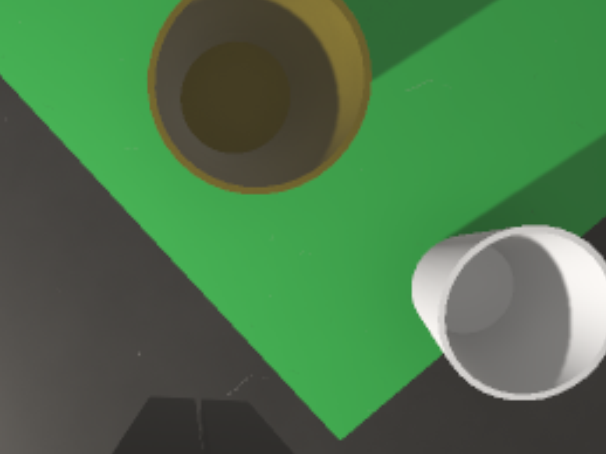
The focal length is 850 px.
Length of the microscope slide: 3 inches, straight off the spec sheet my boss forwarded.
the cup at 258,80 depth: 17 inches
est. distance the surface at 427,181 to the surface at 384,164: 1 inch
